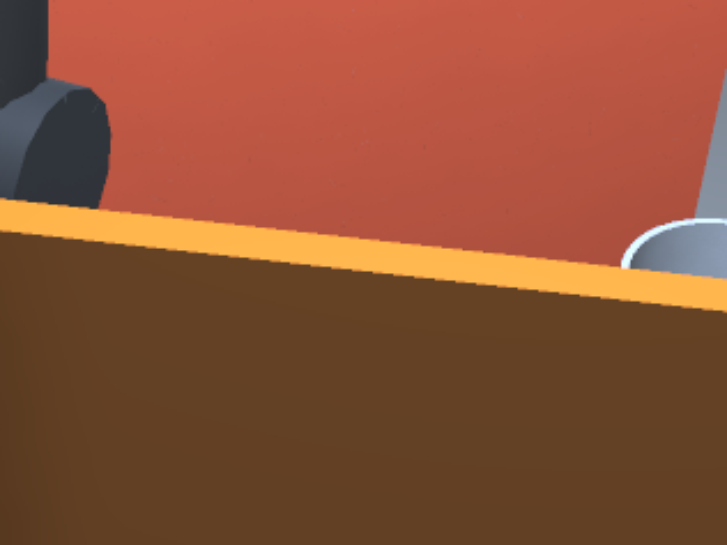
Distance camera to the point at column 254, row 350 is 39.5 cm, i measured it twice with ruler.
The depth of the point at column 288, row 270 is 37.9 cm.
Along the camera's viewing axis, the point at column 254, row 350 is 39.5 cm out.
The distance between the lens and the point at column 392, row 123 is 91.5 cm.
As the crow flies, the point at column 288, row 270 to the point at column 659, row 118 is 61.5 cm.
